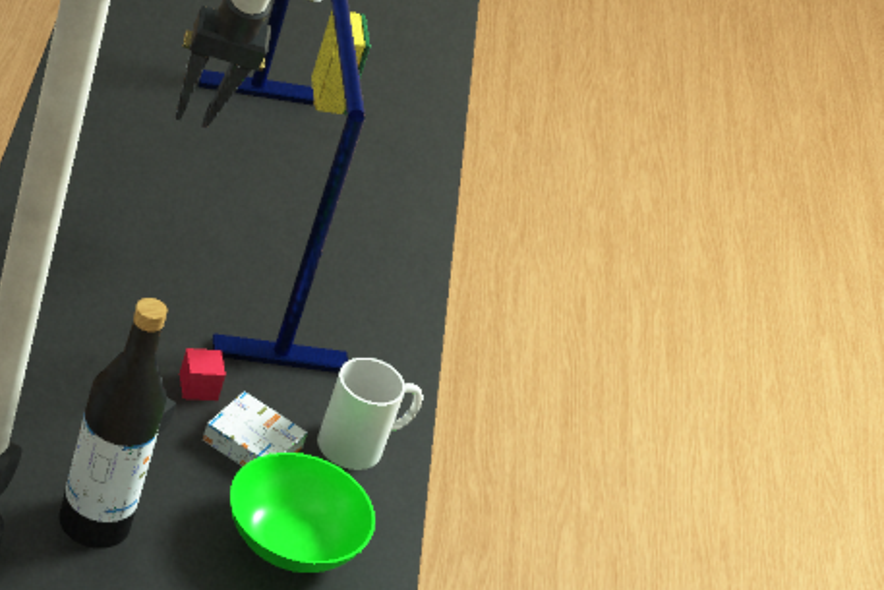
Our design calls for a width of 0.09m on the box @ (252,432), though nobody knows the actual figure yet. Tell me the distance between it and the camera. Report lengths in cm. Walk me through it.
Actual size ≈ 8.0 cm
Edge pixels: (218, 412), (278, 451)
Apparent size = √((278 − 218)² + (451 − 412)²) = 72 px
Focal length ≈ 2260 px
Depth = focal length × actual size / apparent size = 2260 × 8.0 / 72 = 251.1 cm
